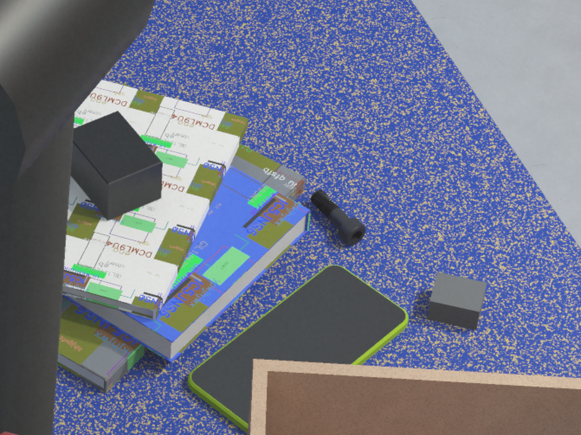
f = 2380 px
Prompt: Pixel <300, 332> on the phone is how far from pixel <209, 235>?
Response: approx. 9 cm

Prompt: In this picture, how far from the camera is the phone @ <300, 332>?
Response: approx. 164 cm

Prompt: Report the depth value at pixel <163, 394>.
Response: approx. 160 cm

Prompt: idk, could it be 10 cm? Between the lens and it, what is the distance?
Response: approx. 160 cm

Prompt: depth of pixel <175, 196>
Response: approx. 167 cm

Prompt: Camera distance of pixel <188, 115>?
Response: approx. 173 cm

